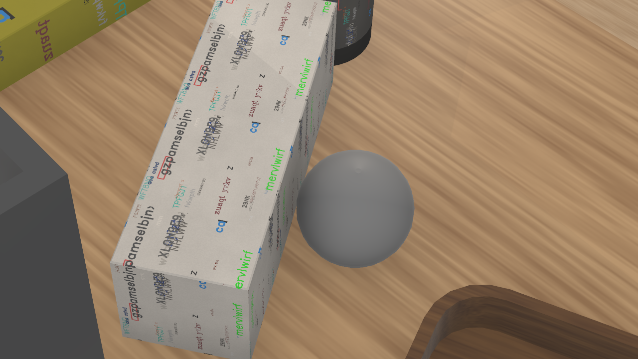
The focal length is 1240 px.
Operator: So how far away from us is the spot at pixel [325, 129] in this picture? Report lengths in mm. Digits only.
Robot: 784
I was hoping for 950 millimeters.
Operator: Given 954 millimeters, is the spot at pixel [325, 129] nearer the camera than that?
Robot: yes
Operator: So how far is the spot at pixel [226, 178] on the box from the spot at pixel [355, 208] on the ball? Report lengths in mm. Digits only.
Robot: 71
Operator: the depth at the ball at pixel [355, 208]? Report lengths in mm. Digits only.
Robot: 668
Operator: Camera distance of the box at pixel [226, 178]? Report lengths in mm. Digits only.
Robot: 664
